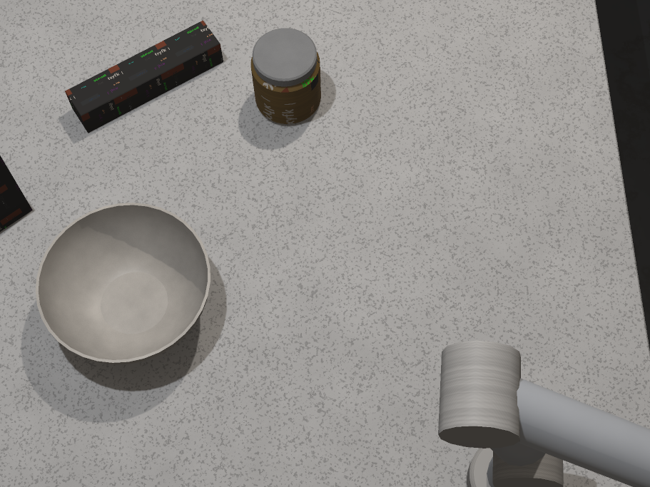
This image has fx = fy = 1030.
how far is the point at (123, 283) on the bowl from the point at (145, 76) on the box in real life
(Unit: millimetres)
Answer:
261
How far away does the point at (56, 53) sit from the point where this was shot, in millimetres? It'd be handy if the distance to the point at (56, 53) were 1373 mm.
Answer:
1317
